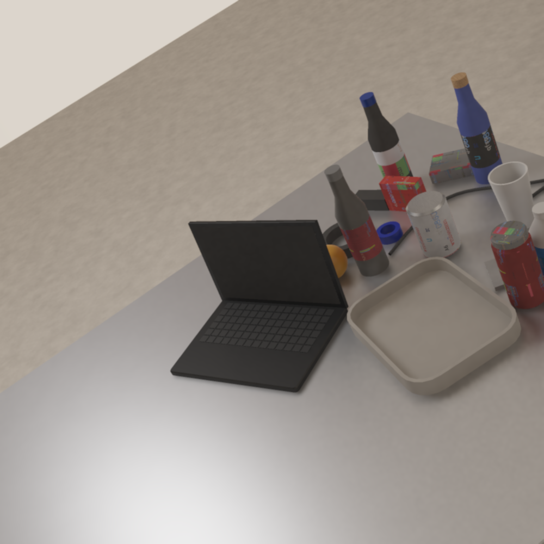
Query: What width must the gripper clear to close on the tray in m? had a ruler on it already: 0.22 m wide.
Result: 0.22 m
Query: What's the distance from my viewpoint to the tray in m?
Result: 1.47 m
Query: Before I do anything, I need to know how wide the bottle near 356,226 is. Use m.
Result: 0.06 m
